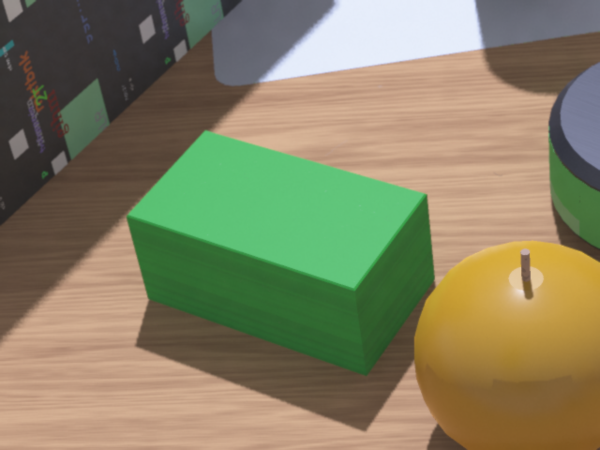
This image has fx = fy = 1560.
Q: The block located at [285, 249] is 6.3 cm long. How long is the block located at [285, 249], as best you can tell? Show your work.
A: Real size ≈ 6.3 cm (as stated)
There's nothing to calculate: the length is 6.3 cm.
